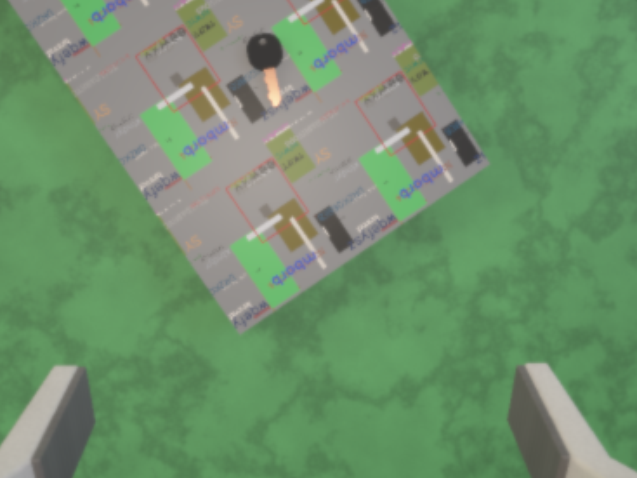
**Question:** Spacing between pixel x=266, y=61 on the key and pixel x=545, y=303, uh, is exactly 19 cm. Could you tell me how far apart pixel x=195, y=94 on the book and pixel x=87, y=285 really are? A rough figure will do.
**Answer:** 11 cm

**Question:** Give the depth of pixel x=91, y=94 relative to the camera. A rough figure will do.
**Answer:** 29 cm

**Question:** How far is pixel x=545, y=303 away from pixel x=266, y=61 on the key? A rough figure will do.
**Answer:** 19 cm

